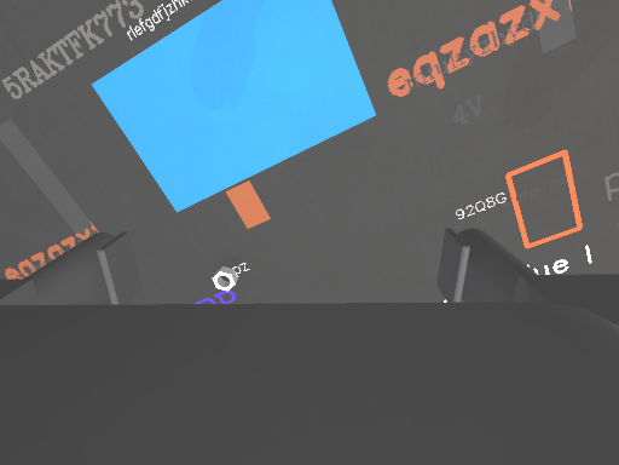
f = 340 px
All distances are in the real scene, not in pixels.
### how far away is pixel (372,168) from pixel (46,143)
13.7 cm

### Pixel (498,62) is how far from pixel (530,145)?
3.4 cm

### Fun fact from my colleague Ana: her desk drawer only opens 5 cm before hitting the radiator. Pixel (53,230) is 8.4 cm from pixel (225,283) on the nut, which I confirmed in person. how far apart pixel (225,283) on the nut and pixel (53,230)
8.4 cm

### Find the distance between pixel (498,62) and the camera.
11.9 cm

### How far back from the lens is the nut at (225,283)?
16.2 cm

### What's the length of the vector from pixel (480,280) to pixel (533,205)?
7.3 cm

